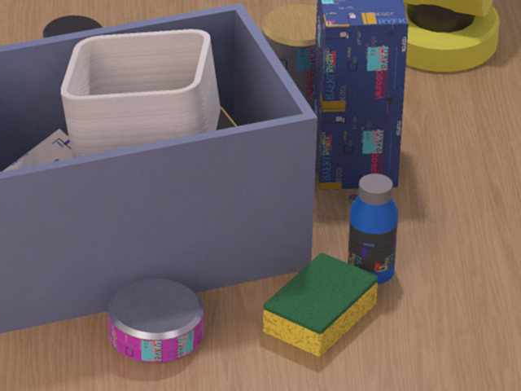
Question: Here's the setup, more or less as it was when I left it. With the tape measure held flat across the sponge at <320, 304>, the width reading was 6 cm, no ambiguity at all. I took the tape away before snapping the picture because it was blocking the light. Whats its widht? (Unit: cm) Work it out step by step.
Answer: Physical size ≈ 6.0 cm (as stated)
Answer: 6.0 cm
